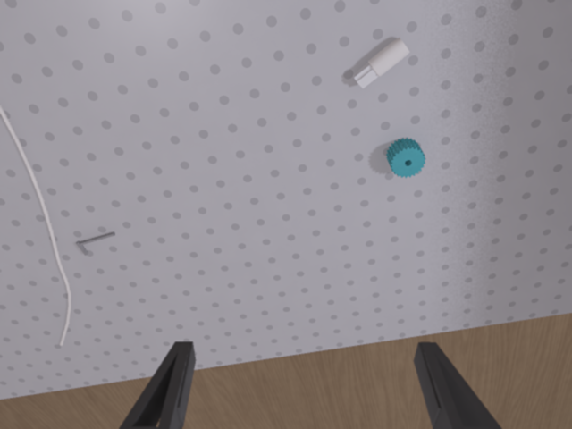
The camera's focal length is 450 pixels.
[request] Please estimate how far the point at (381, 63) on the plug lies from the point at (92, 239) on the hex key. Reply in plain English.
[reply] Straight line: 30.9 cm.
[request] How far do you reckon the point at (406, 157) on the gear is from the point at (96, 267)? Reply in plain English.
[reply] ~32.4 cm
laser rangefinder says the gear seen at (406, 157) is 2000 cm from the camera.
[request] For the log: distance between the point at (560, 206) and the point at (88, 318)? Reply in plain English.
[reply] Roughly 50.7 cm.
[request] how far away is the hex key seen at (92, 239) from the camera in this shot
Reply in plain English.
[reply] The depth is 43.8 cm.
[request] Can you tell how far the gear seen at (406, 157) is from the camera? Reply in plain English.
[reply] Roughly 37.7 cm. The 2000 cm figure must have the wrong number or unit.
